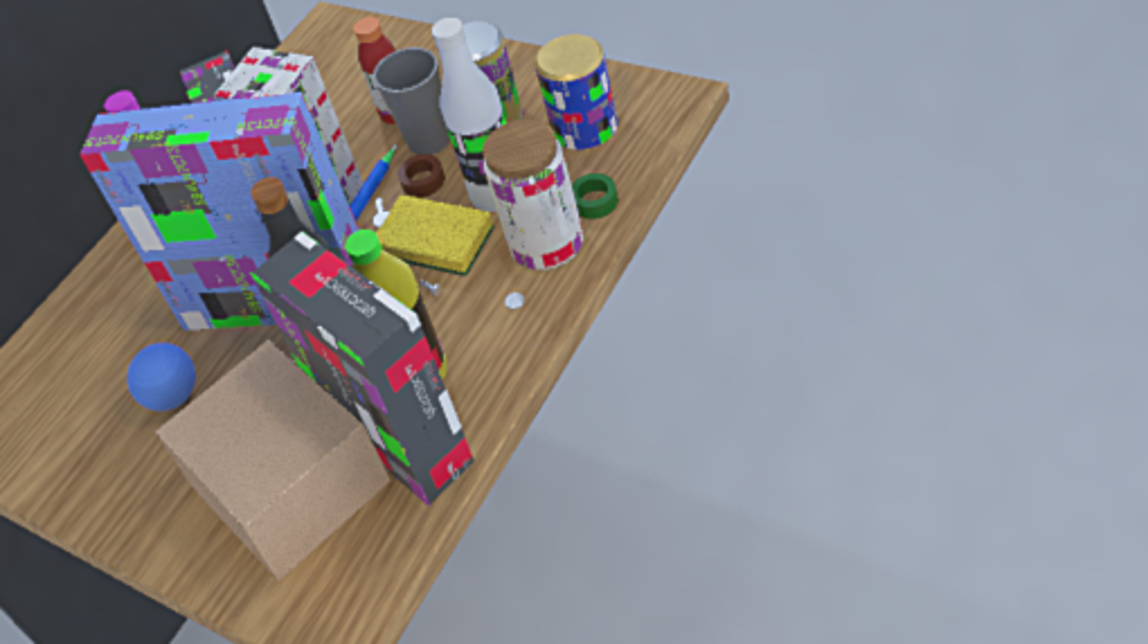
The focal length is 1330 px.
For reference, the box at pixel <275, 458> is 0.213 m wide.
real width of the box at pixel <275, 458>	0.213 m
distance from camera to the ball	1.634 m
